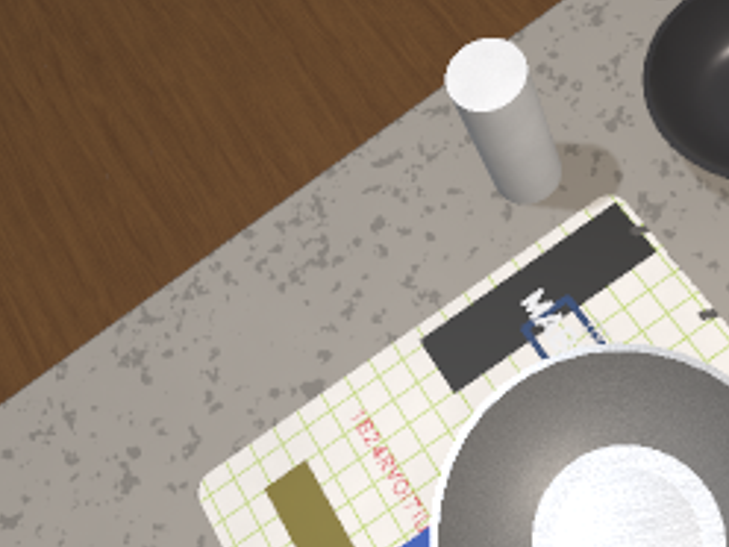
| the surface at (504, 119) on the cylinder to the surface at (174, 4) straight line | 1336mm |
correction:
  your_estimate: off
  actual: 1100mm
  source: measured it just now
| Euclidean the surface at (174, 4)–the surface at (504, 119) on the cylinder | 1100mm |
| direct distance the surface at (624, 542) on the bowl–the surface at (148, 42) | 1134mm |
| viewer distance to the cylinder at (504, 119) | 312mm |
